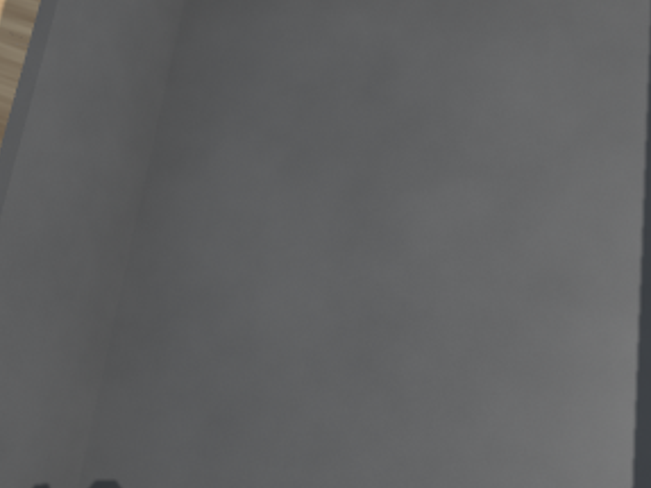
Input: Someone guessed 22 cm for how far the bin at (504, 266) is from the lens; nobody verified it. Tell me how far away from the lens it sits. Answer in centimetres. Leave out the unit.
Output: 26
